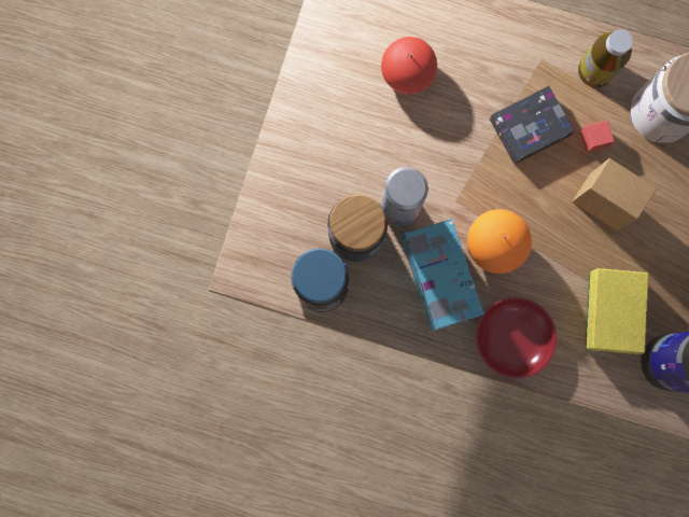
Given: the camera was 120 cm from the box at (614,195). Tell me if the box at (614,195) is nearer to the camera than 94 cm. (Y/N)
N.
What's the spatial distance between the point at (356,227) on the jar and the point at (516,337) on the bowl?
28.2 cm.
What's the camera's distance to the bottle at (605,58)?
122.6 cm.
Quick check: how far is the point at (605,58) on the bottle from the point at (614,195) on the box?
18.7 cm.
